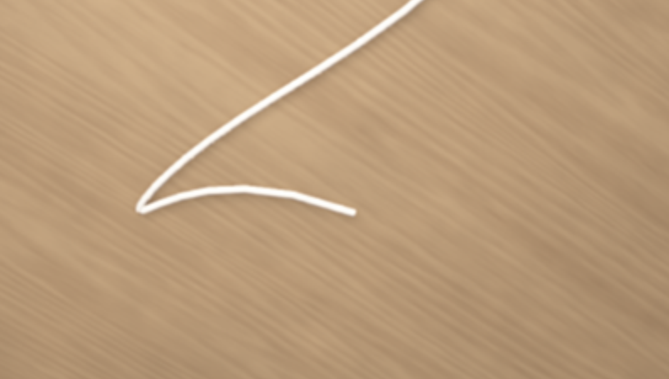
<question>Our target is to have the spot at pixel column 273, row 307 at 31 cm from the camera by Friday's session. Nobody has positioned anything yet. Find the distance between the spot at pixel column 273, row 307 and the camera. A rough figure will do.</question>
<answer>~37 cm</answer>
